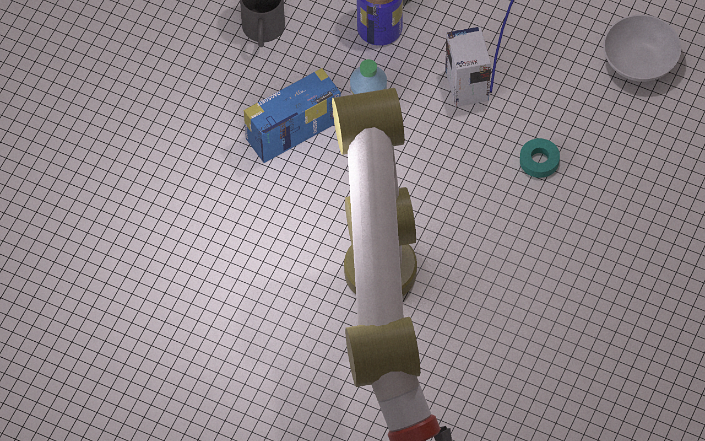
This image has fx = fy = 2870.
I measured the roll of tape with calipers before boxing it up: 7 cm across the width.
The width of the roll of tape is 7 cm.
